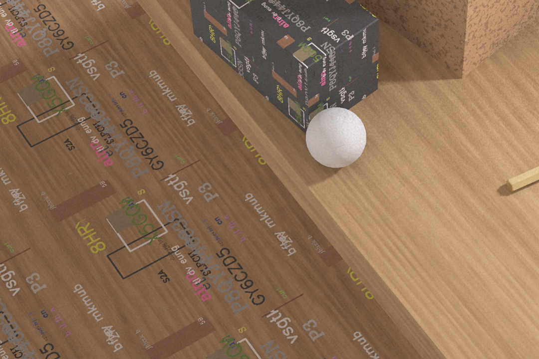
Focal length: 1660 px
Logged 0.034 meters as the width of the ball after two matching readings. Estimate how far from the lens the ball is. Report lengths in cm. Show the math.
Actual span = 3.4 cm (from the question)
Endpoints: (306, 137), (366, 137)
Span in pixels = 366 - 306 = 60 px
Depth = focal length · actual span / span in pixels = 1660 · 3.4 / 60 = 94.1 cm
